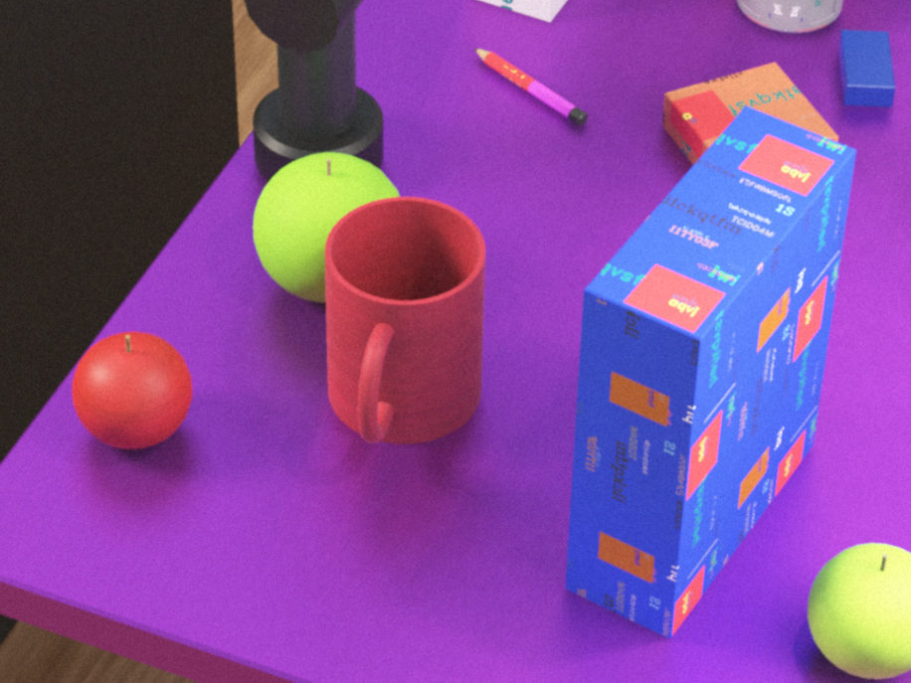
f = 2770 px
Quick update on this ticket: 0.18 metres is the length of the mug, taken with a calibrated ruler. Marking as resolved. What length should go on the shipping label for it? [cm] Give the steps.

Actual size: about 18.0 cm (as stated)
No estimate is needed, so the answer is 18.0 cm.
